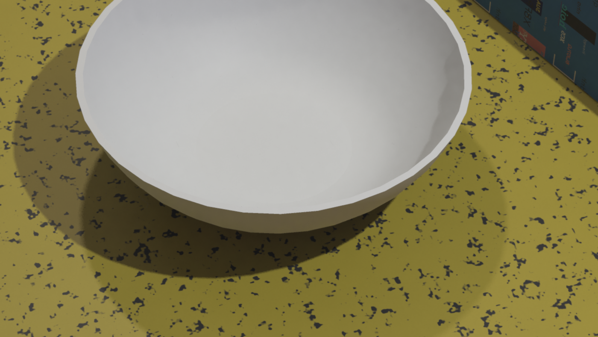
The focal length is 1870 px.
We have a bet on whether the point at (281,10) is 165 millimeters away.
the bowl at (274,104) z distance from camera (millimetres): 815
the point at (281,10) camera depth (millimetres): 828
